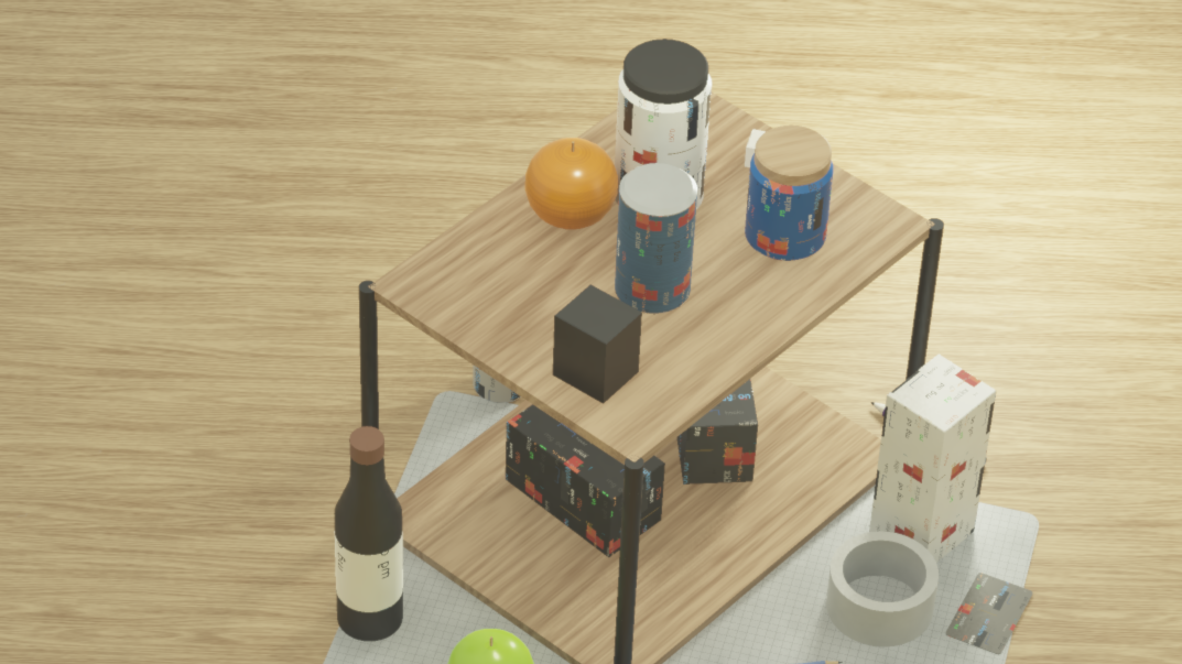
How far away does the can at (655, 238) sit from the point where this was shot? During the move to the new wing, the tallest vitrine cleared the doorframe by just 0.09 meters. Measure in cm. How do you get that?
Physical size ~ 13.3 cm
Edges: (651, 313), (659, 162)
Size in pixels = sqrt((659 - 651)**2 + (313 - 162)**2) = 151 px
Focal length ~ 3650 px
Distance = focal length * physical size / size in pixels = 3650 * 13.3 / 151 = 321.5 cm
